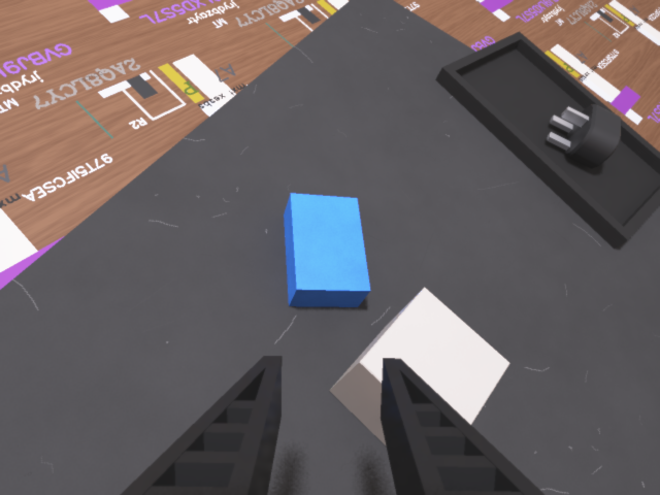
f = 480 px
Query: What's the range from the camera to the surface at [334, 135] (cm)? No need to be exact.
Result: ~33 centimeters.
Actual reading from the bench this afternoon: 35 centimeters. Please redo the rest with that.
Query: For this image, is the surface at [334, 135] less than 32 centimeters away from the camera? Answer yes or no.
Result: No.
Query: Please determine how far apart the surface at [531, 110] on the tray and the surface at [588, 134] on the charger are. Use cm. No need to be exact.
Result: ~6 centimeters.
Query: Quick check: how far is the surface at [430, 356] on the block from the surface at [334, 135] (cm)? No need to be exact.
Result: ~19 centimeters.
